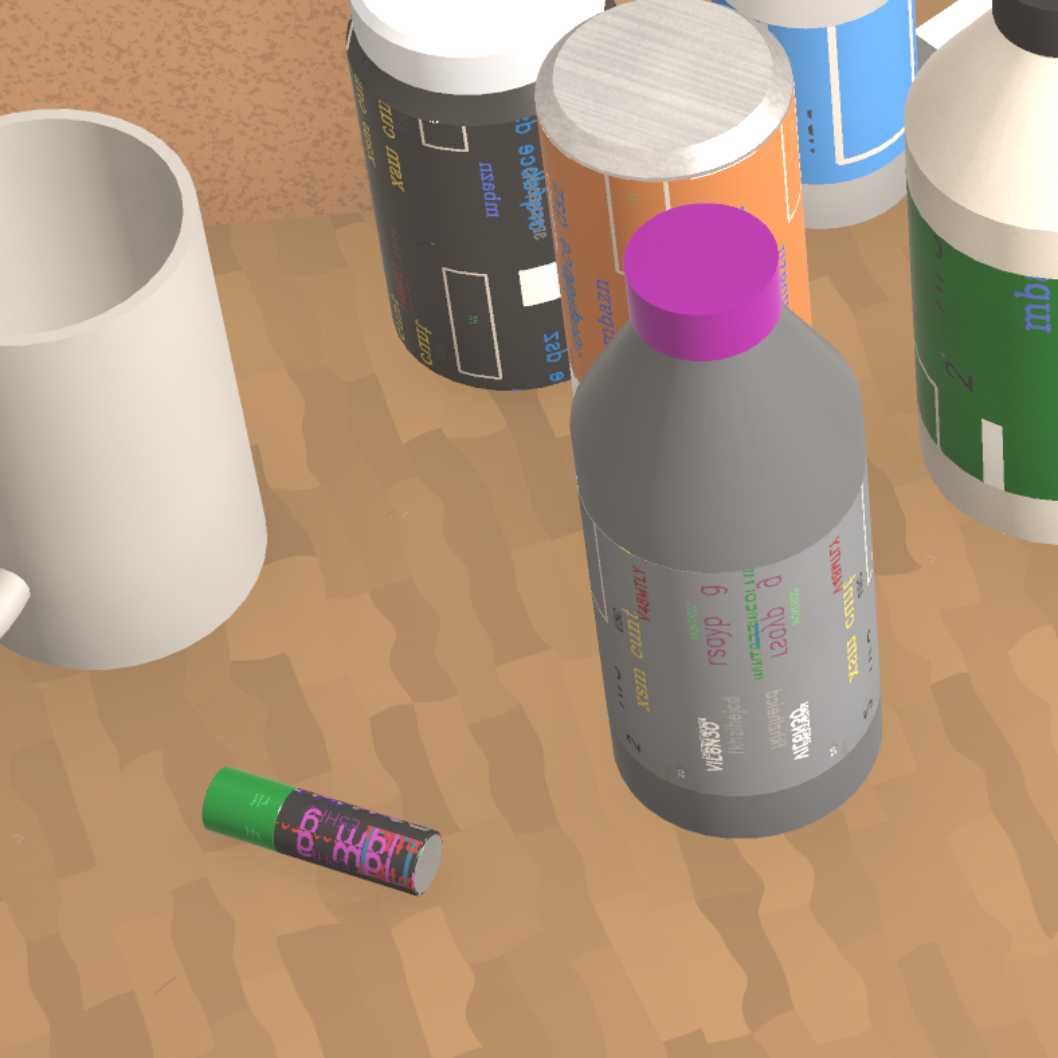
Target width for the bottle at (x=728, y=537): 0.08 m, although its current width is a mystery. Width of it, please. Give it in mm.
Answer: 57
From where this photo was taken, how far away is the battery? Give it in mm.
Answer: 980
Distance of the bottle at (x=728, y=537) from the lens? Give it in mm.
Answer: 918
